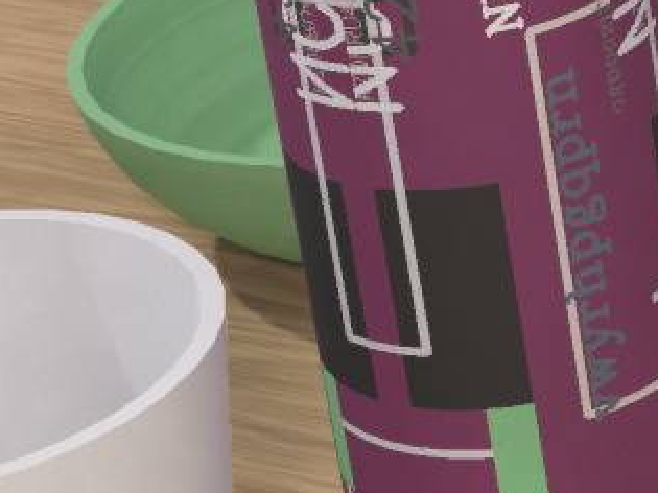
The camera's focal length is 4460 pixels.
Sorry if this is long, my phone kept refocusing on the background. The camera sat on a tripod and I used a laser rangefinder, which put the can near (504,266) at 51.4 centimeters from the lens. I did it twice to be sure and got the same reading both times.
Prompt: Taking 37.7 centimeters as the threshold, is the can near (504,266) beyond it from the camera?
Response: yes

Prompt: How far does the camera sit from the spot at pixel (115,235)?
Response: 52.7 centimeters

